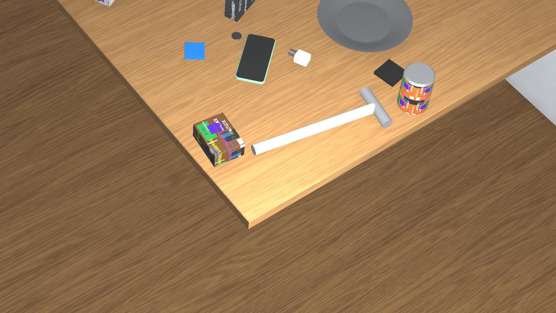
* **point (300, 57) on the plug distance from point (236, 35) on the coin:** 18 centimeters
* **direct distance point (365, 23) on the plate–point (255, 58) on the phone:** 31 centimeters
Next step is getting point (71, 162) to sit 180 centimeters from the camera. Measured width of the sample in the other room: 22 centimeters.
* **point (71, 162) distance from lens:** 376 centimeters
